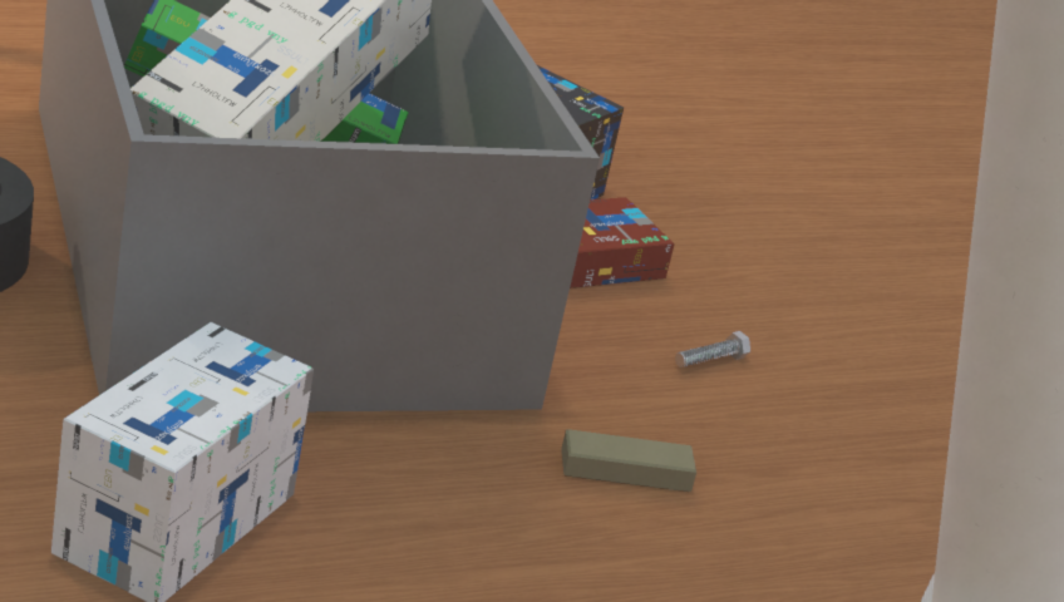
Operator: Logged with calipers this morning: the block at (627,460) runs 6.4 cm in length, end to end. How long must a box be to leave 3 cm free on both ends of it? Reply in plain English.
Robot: Going by the figure you gave, it's 12.4 cm.
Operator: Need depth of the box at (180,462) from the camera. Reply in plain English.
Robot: The depth is 79.5 cm.
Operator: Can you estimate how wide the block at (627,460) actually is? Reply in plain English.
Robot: 2.3 cm wide.
